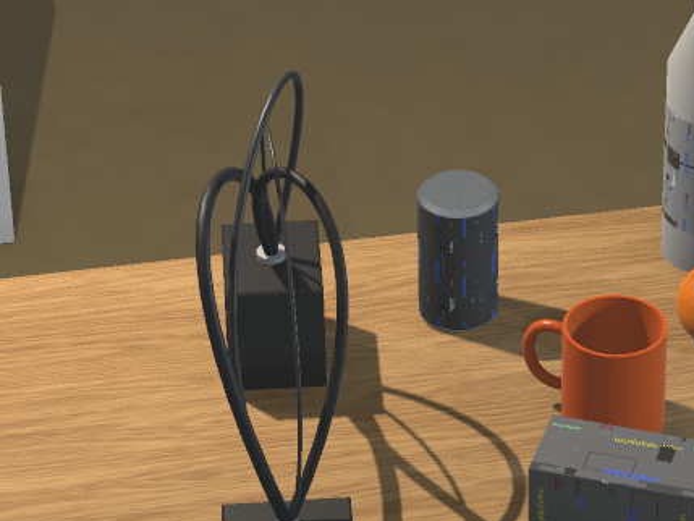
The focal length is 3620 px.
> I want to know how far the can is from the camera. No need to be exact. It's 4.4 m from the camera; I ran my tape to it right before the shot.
It's 4.4 m away.
